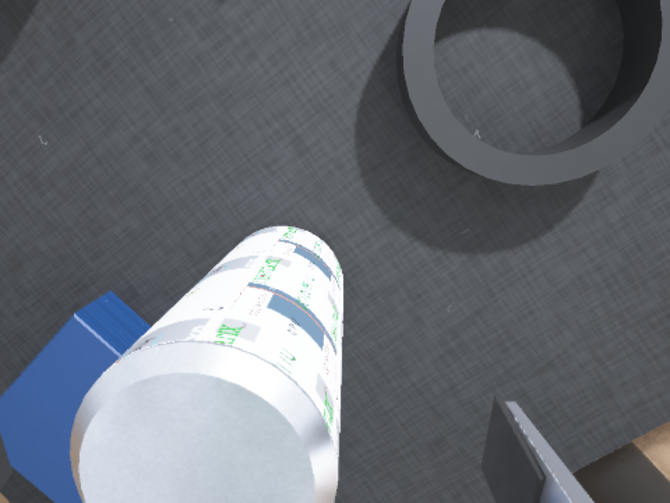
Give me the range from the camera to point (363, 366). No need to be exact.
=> 9 inches.
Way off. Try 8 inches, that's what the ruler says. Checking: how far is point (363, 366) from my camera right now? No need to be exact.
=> 8 inches.
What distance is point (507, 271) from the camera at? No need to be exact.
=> 8 inches.
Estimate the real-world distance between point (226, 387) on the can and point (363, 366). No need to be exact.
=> 5 inches.
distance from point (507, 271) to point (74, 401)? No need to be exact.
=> 7 inches.
